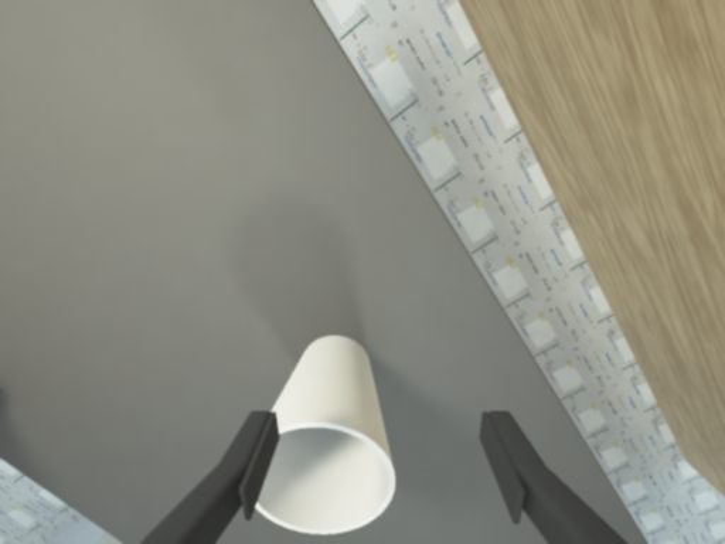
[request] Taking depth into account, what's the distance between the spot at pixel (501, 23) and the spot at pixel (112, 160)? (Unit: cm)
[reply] 75.1 cm.
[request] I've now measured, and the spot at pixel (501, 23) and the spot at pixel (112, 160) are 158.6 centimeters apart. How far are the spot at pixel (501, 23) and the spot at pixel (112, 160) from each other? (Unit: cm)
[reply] 158.6 cm.
